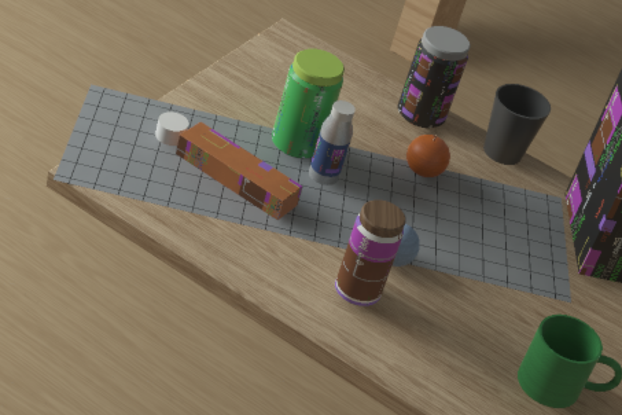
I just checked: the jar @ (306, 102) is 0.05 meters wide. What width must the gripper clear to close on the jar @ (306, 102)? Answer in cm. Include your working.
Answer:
True size = 5.0 cm (given)
Answer: 5.0 cm
